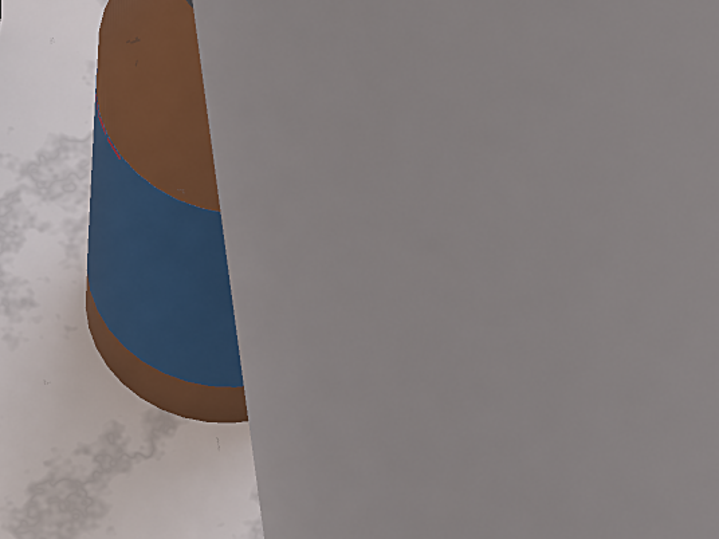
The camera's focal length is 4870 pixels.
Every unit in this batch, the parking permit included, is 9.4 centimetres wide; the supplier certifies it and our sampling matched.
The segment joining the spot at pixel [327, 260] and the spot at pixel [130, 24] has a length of 30.3 centimetres.
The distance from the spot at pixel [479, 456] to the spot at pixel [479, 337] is 2.9 centimetres.
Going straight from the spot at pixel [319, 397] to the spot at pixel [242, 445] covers 34.5 centimetres.
